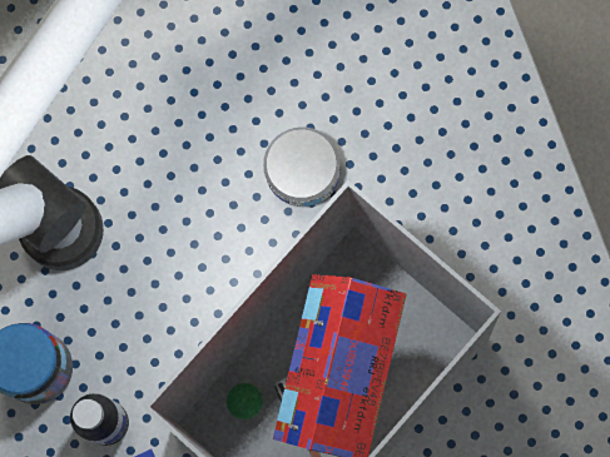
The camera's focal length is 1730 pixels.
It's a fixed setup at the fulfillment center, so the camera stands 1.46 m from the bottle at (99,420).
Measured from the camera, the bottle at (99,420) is 1.46 m away.
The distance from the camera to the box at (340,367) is 1.35 m.
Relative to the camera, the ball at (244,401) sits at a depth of 1.52 m.
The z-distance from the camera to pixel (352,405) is 1.36 m.
